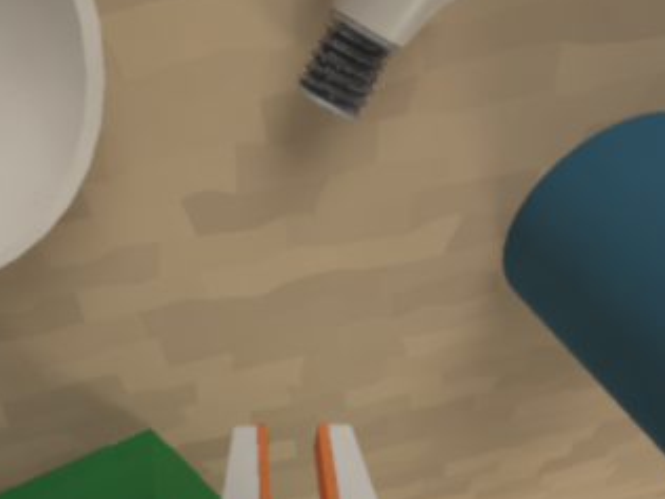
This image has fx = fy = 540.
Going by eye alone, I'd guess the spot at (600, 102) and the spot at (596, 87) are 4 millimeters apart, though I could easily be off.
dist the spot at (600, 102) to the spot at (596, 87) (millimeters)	5
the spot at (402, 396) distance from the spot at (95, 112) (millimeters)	166
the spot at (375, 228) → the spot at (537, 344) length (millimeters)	100
